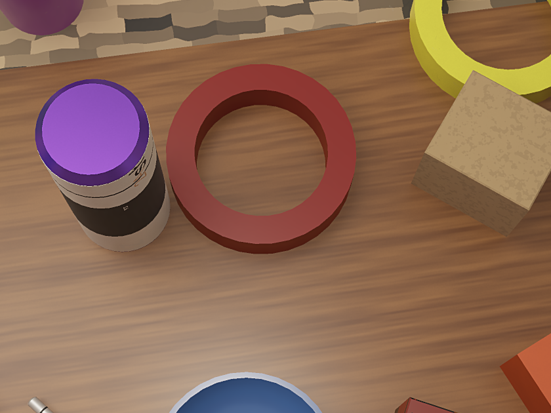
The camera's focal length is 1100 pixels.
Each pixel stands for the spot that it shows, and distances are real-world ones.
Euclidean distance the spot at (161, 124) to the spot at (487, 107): 19.2 centimeters
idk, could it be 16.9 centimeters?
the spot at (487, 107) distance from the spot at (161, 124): 19.2 centimeters
